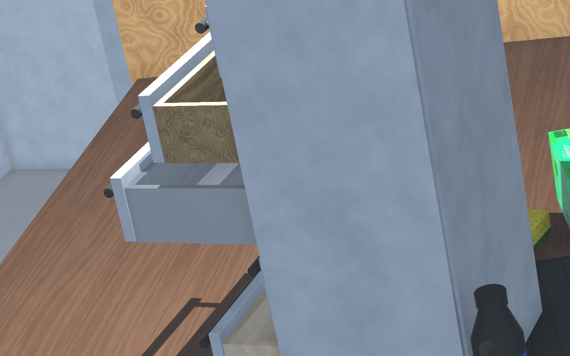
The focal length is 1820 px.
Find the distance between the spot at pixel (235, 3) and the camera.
1.63 m
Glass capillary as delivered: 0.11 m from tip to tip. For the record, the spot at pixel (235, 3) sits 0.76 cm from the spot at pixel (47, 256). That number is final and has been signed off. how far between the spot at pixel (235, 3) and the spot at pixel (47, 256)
It looks closer to 0.76 m, so I'd double-check that 0.76 cm.
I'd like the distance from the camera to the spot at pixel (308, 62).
1.63 m
